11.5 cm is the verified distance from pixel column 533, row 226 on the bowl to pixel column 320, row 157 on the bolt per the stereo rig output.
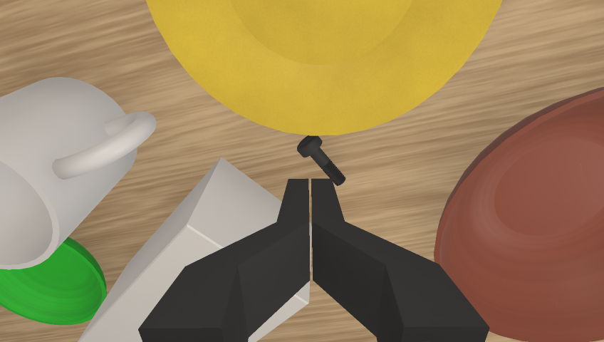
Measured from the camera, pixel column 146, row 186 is 18.6 cm away.
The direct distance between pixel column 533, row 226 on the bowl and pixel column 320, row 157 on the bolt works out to 11.5 cm.
